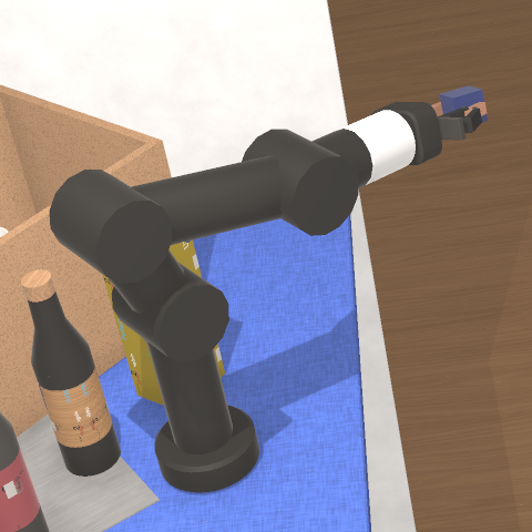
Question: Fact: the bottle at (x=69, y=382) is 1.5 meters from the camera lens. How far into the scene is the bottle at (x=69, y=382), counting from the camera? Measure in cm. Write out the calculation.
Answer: Distance = 150.0 cm, as given
No estimate is needed, so the answer is 150.0 cm.
